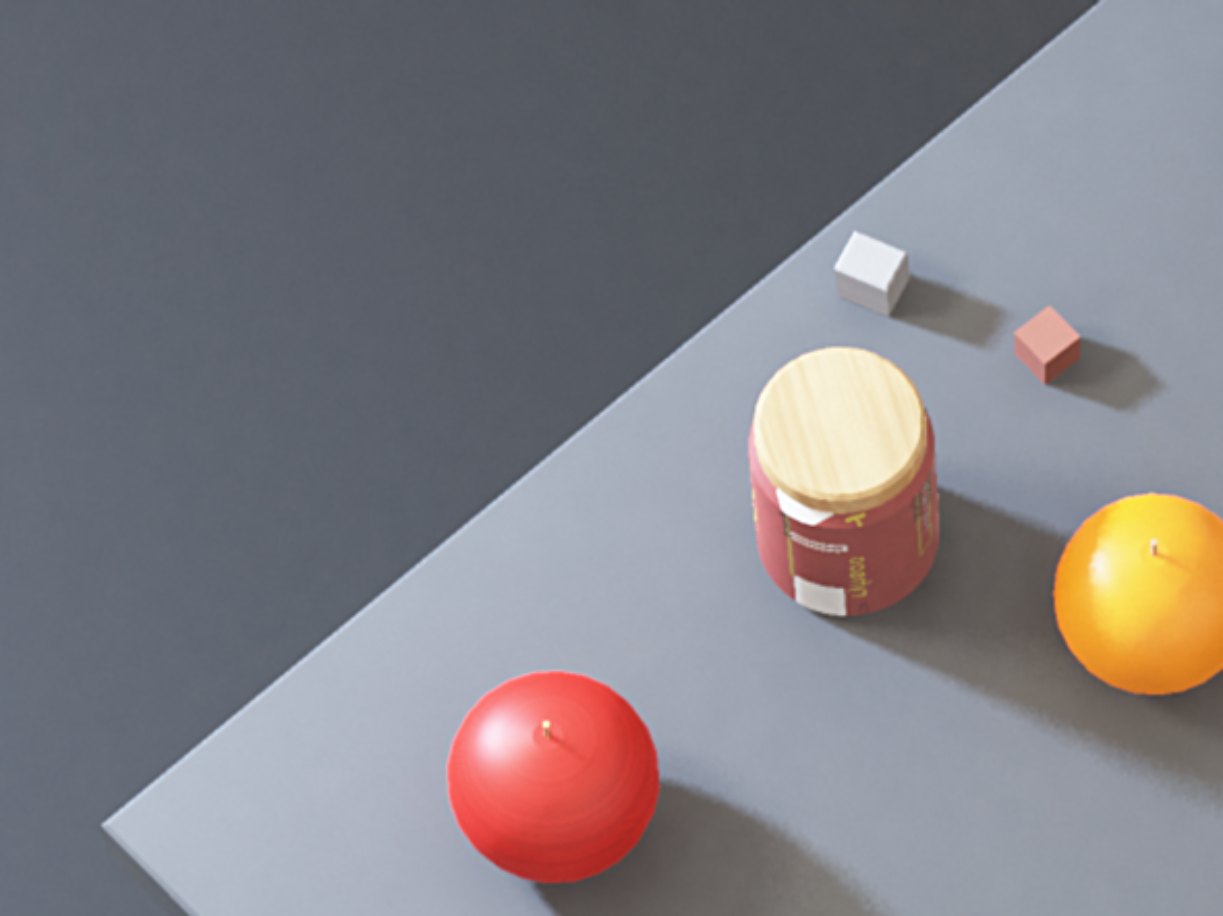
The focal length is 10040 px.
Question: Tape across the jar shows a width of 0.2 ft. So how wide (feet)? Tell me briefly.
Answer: The jar measures 0.2 ft across.

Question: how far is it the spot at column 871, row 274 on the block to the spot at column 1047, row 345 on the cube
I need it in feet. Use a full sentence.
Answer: Measured point to point, the spot at column 871, row 274 on the block and the spot at column 1047, row 345 on the cube are 0.2 ft apart.

